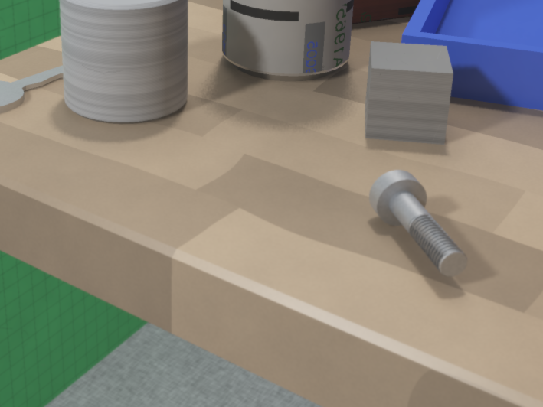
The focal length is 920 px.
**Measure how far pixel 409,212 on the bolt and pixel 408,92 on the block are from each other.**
6.7 centimeters

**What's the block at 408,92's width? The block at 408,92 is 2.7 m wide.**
About 2.7 centimeters, going by the photo. Is 2.7 m a typo?

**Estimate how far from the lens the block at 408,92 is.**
31.1 centimeters

